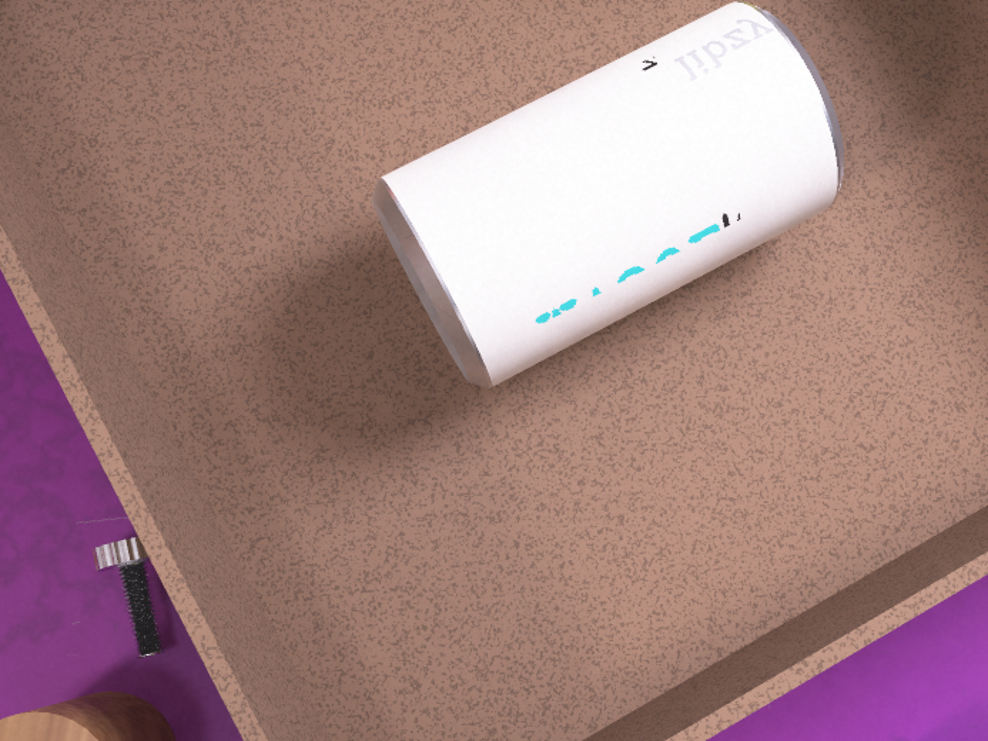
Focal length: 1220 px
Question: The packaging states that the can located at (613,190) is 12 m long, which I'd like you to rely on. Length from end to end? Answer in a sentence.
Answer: I think there's been a mix-up: it looks like 12.2 centimeters, not 12 m.

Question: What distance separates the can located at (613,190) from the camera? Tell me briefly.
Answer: Close to 32 centimeters.

